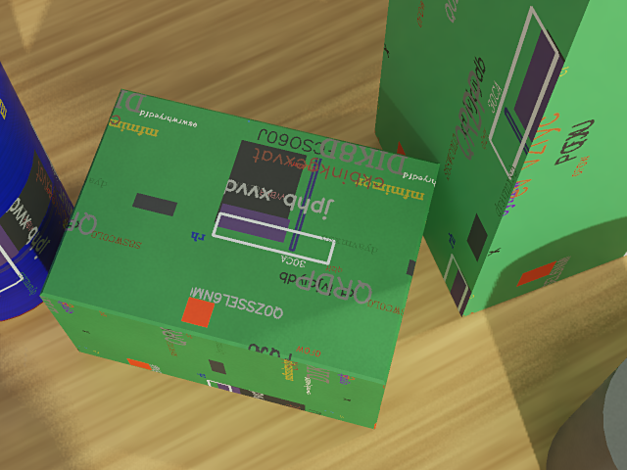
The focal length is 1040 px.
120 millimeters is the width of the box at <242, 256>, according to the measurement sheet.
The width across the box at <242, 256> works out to 120 millimeters.
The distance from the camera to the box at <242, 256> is 357 millimeters.
